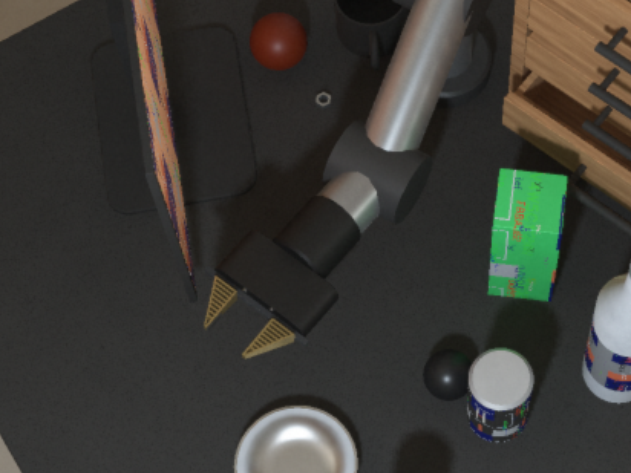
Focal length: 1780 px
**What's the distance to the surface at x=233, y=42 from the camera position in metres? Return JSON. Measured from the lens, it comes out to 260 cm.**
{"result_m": 2.6}

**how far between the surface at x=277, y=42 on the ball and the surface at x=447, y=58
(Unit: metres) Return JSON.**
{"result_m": 0.31}

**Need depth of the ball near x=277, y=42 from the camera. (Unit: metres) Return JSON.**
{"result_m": 2.52}

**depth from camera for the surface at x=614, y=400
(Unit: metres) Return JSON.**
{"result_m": 2.35}

